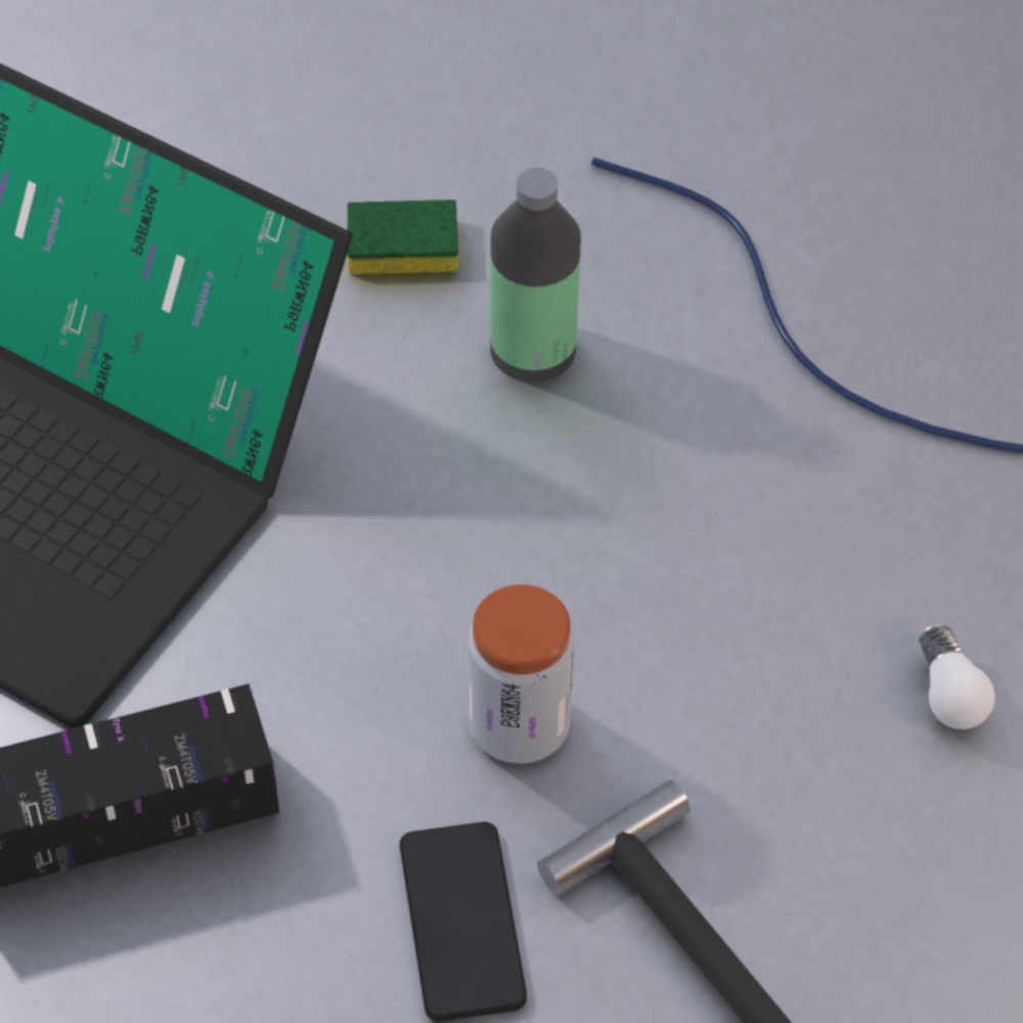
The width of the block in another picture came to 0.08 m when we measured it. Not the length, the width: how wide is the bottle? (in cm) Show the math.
Distance ≈ 202.2 cm
Edge pixels: (490, 273), (578, 276)
Size in pixels = √((578 - 490)² + (276 - 273)²) = 88 px
Focal length ≈ 2720 px
Physical size = distance · size in pixels / focal length = 202.2 · 88 / 2720 = 6.5 cm
